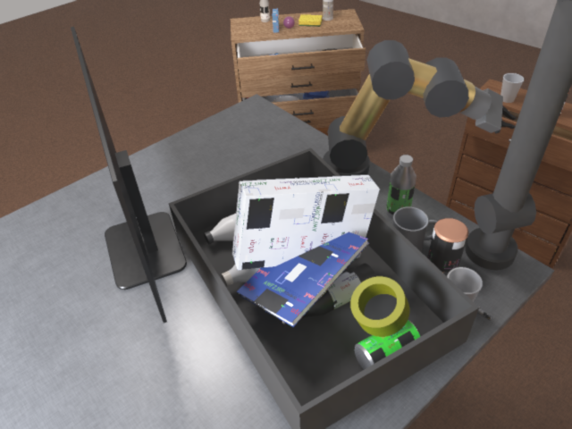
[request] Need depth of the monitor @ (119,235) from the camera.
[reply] 51.1 inches.
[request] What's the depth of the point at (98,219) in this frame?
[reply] 53.5 inches.
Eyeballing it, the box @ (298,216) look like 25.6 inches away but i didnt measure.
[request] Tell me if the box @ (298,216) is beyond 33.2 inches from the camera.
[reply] Yes.
